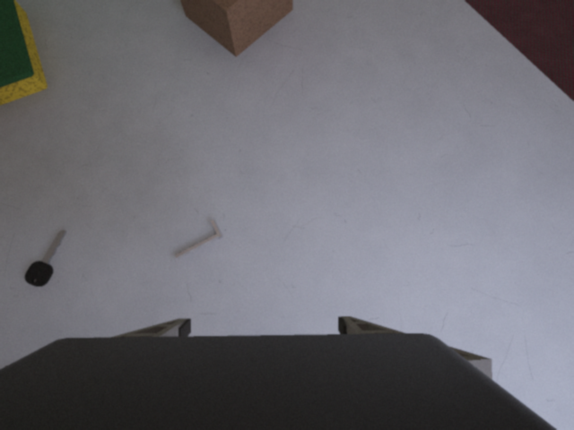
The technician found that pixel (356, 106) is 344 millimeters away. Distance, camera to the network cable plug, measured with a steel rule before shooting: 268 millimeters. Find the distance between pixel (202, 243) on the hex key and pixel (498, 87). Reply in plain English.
It comes to 335 millimeters.
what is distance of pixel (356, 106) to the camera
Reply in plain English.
It's 344 millimeters away.
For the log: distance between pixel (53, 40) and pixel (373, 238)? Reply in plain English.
Straight line: 402 millimeters.
